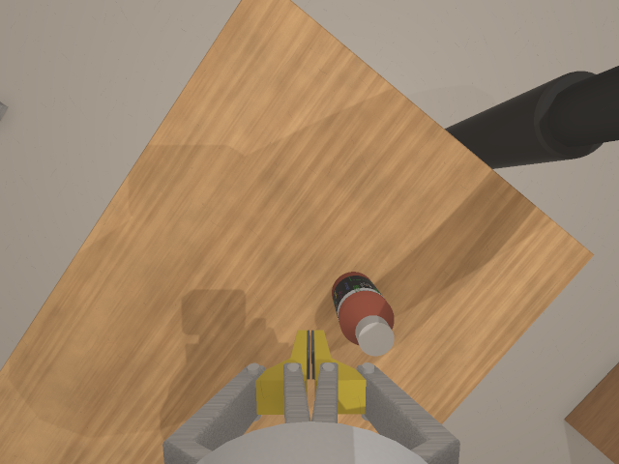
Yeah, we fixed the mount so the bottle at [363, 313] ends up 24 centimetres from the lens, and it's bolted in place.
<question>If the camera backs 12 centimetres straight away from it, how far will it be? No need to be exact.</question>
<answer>36 centimetres</answer>
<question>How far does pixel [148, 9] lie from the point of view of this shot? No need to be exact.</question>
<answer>93 centimetres</answer>
